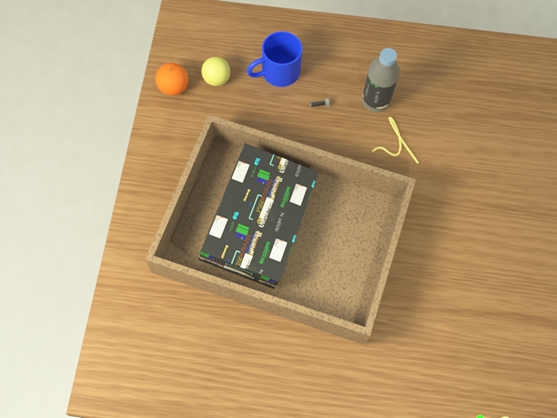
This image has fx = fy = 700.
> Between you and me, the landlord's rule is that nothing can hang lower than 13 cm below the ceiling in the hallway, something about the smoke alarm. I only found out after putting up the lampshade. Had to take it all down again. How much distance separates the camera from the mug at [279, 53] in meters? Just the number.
1.44
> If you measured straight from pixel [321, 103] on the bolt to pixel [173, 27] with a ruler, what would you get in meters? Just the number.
0.36
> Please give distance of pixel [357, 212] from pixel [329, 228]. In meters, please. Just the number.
0.06
